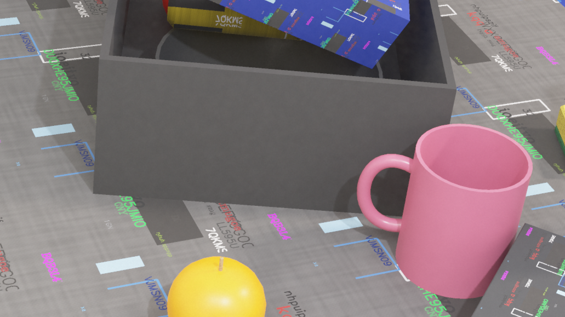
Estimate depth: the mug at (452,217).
1005 millimeters
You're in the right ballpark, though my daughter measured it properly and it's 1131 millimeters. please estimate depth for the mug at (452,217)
1131 millimeters
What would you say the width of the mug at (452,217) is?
135 millimeters
